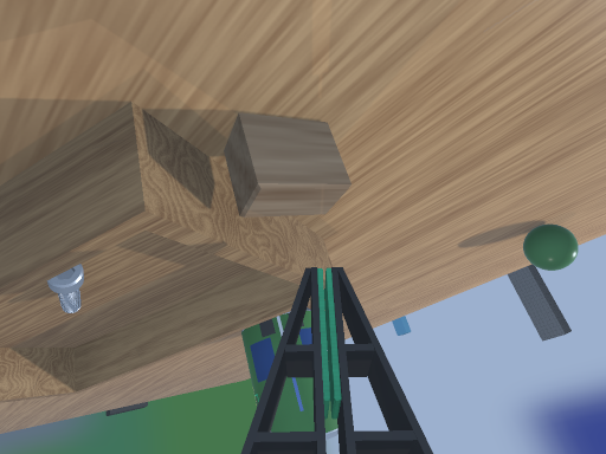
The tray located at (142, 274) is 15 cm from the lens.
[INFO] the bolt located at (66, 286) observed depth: 11.7 cm
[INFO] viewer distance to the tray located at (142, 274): 15 cm
